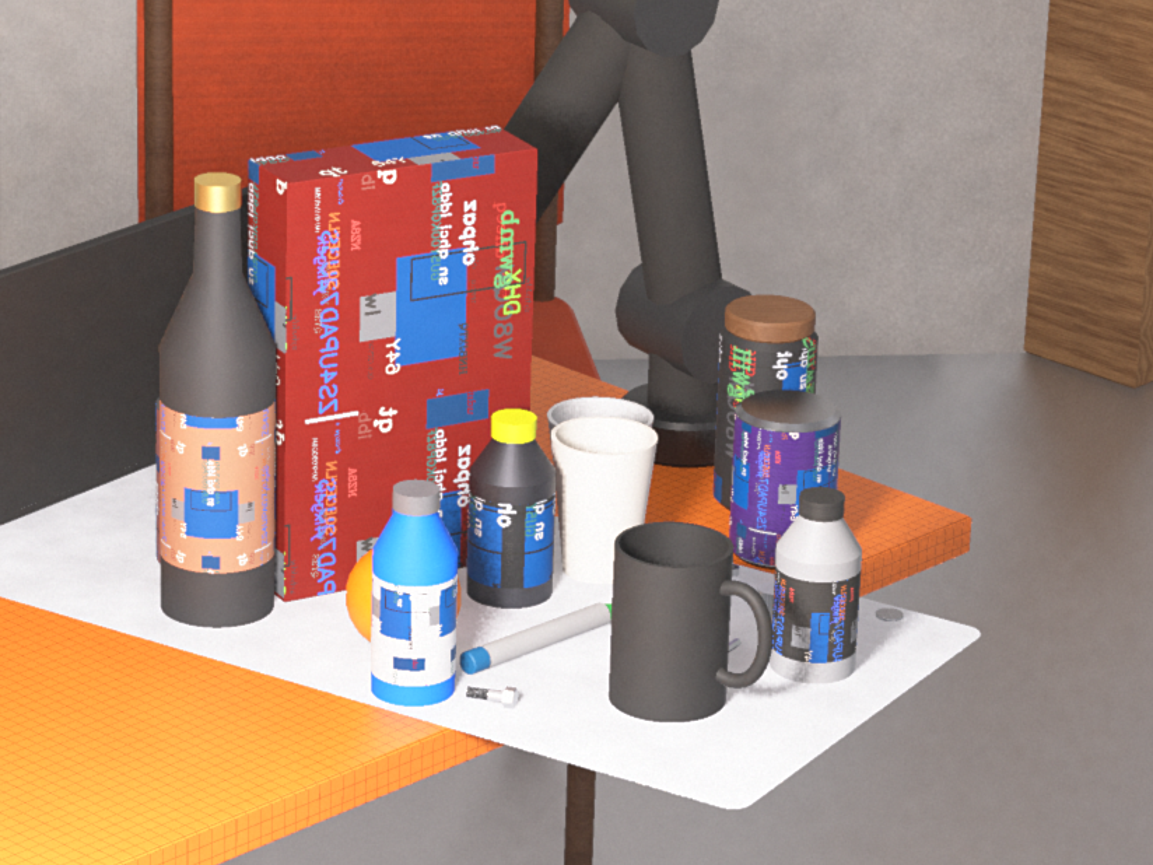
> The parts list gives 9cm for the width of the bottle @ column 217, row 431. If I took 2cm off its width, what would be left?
7cm.
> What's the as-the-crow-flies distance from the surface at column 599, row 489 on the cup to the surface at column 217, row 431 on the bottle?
33cm.
